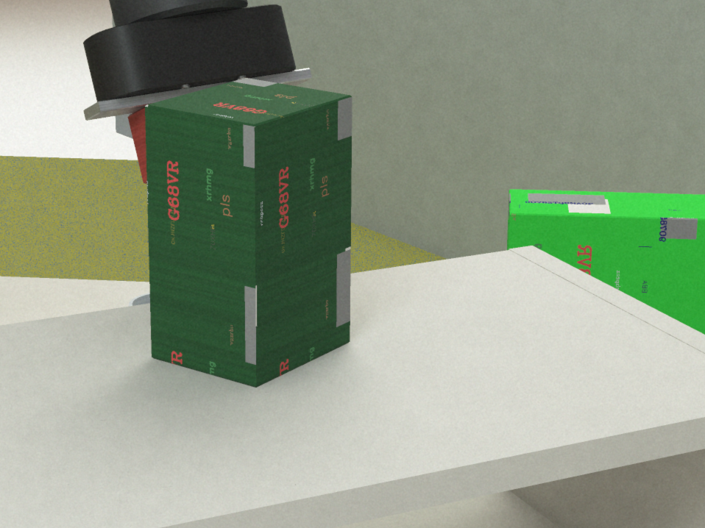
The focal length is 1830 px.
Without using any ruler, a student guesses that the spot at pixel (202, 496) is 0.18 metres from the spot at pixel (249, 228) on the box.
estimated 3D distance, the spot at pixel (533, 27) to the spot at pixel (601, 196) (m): 3.5
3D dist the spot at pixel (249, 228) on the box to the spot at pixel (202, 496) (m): 0.14
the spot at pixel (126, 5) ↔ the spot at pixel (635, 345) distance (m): 0.32
